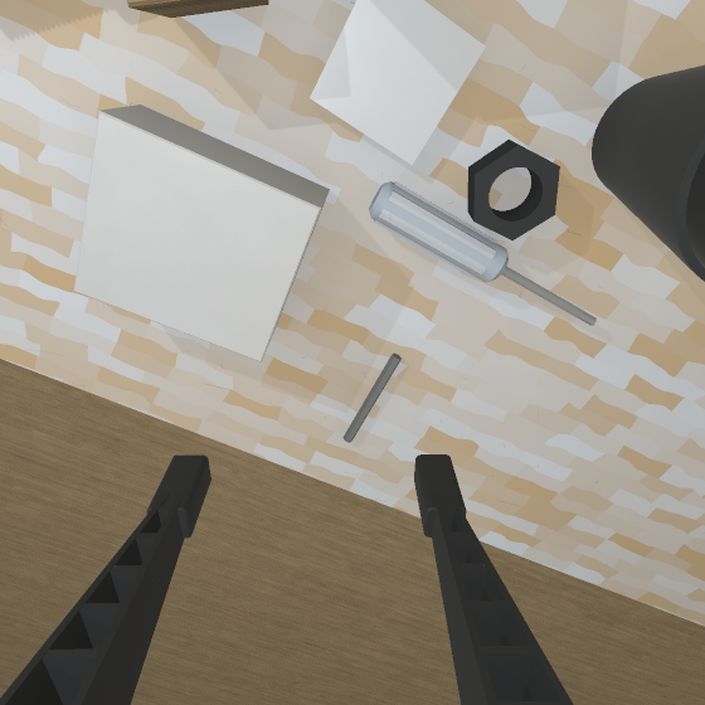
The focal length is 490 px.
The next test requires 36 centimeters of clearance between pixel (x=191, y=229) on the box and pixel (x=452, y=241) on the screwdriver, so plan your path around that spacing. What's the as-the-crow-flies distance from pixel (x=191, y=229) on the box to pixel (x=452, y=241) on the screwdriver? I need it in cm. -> 12.5 centimeters
